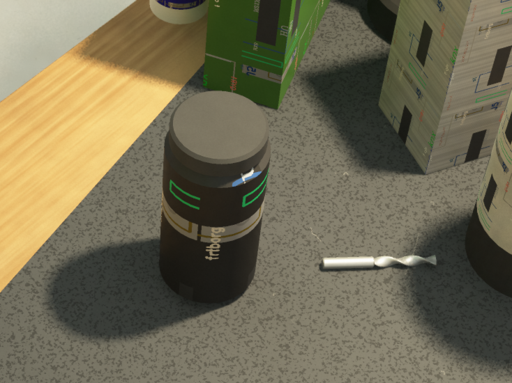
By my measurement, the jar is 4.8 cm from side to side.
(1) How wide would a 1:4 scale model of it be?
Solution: 1.2 cm
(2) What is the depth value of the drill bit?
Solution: 73.3 cm
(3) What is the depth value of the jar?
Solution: 64.8 cm
